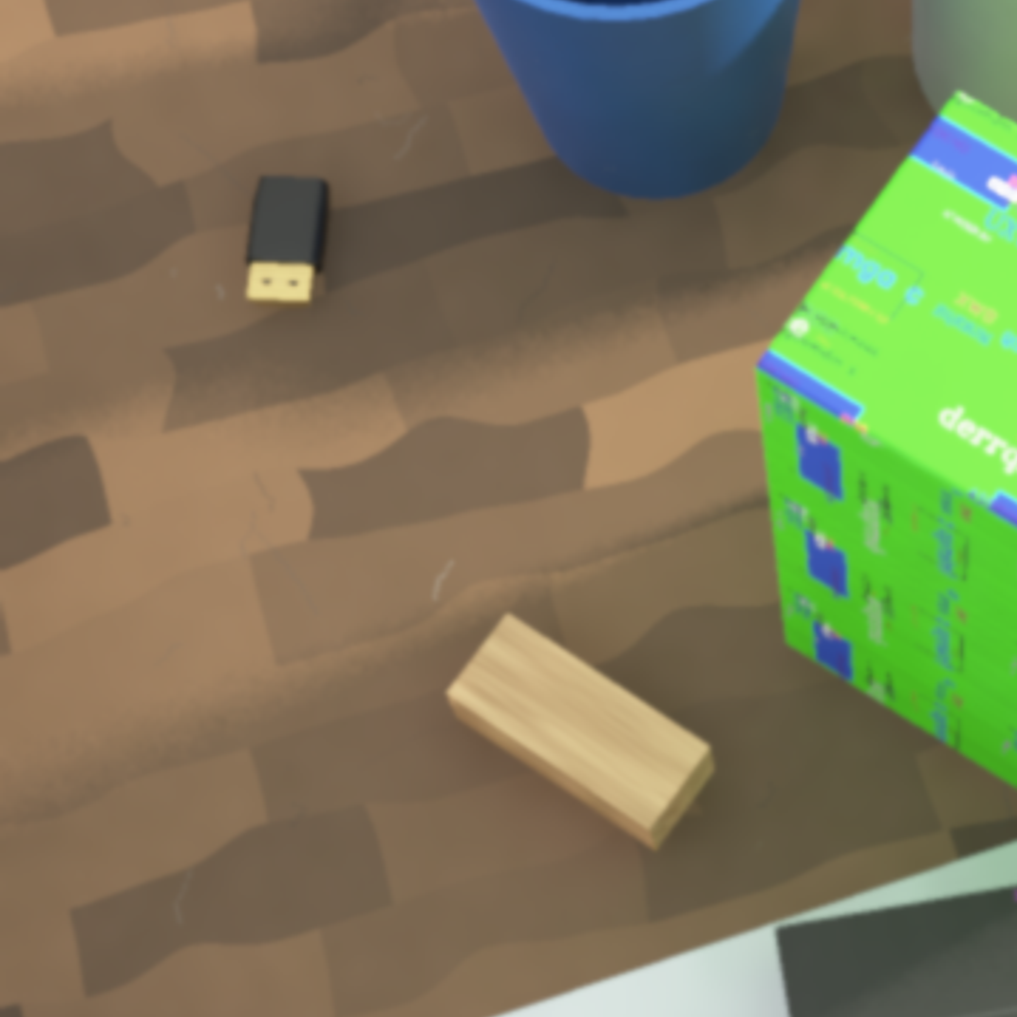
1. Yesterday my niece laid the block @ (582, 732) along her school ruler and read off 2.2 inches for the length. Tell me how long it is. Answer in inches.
2.2 inches.
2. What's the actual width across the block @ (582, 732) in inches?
0.9 inches.
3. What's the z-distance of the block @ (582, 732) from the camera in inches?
27.4 inches.
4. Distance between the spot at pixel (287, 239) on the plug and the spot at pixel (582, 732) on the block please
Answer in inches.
5.5 inches.
